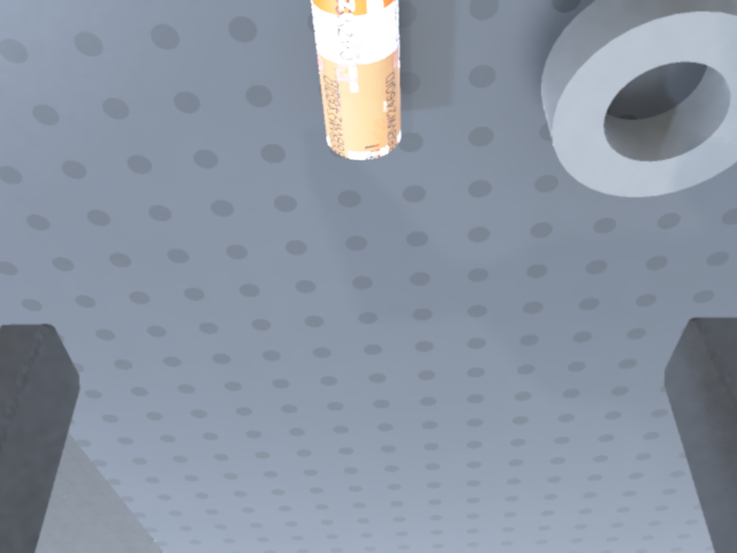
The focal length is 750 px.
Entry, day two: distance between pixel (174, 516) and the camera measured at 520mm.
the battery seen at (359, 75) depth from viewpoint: 223mm
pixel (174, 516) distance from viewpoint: 520mm
